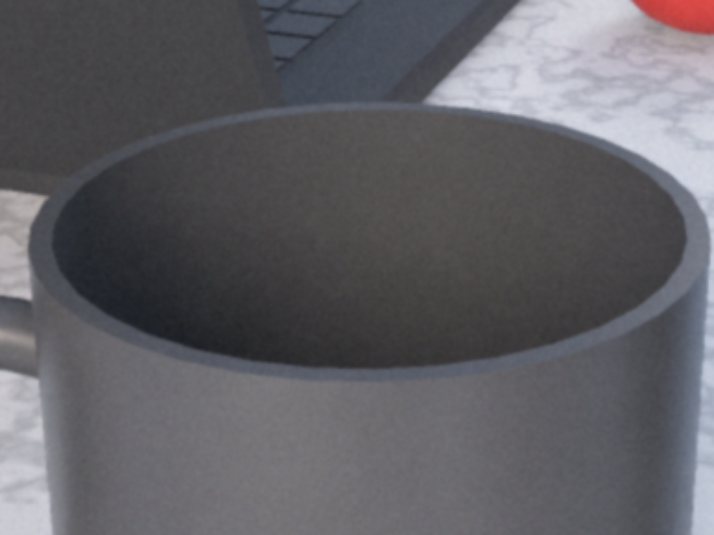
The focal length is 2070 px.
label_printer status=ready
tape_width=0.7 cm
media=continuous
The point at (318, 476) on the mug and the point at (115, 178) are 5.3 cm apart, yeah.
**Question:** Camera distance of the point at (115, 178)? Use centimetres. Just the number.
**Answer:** 21.5

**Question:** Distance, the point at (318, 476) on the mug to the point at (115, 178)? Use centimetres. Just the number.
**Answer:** 5.3

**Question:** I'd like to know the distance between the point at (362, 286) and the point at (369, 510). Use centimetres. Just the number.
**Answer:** 6.4

